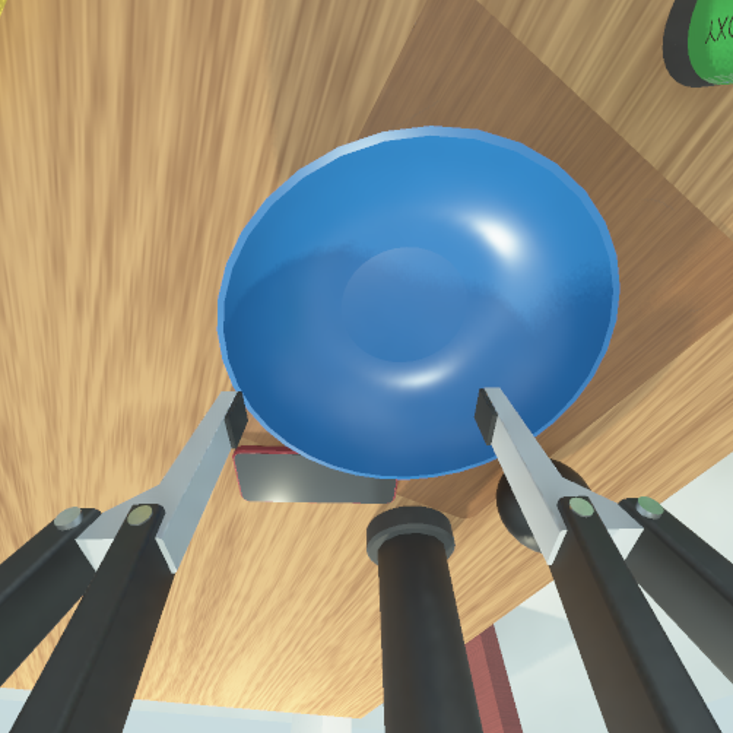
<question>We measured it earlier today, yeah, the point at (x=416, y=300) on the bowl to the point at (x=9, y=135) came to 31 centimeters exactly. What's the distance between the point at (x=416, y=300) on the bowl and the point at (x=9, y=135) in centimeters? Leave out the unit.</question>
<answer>31</answer>
